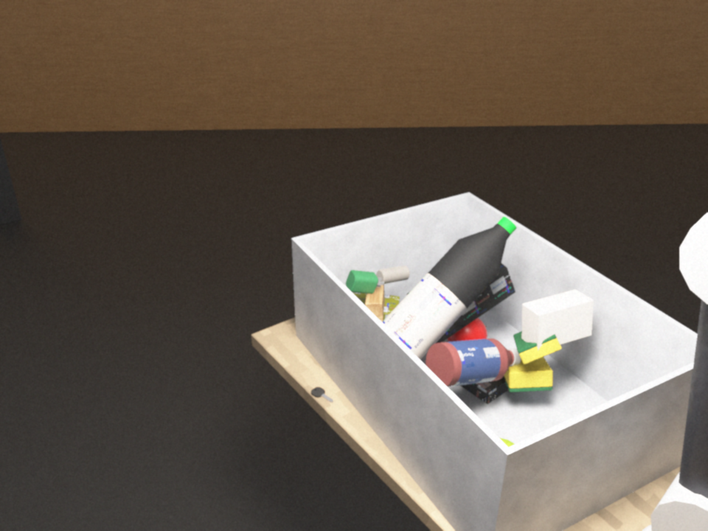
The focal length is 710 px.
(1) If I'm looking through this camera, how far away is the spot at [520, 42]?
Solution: 4.401 m
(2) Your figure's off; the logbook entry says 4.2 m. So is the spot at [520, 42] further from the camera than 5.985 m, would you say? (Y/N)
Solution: N
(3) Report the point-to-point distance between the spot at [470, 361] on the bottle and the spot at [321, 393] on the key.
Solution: 0.278 m
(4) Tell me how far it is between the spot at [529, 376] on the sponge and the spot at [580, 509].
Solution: 0.225 m
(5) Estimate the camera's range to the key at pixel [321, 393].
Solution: 1.199 m
